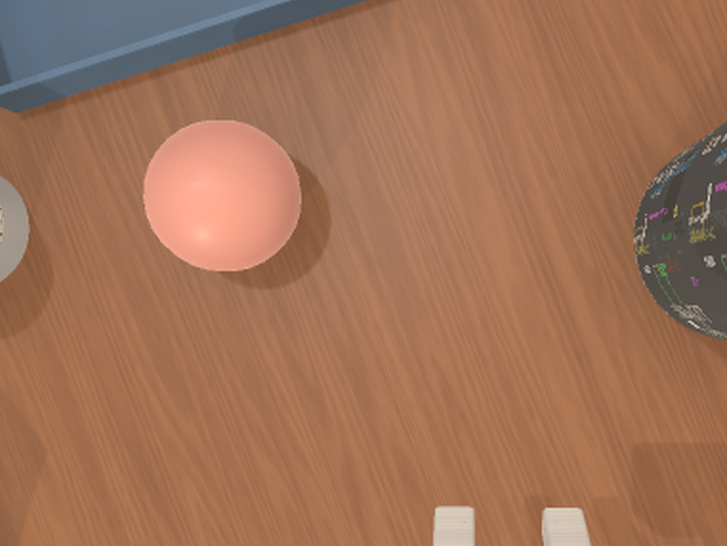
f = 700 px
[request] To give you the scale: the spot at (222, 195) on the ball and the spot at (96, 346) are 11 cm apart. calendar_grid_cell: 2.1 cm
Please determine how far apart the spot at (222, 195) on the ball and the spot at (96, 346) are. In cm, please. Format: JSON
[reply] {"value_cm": 11}
